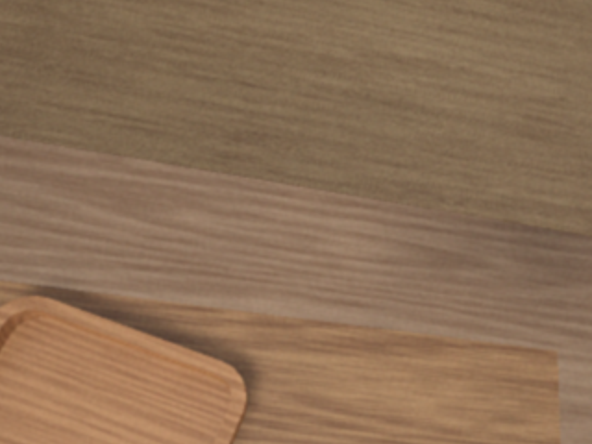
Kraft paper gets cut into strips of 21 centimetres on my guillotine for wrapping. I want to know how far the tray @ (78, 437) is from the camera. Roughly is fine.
36 centimetres

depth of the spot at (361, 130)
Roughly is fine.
148 centimetres

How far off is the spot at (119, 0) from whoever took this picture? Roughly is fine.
161 centimetres

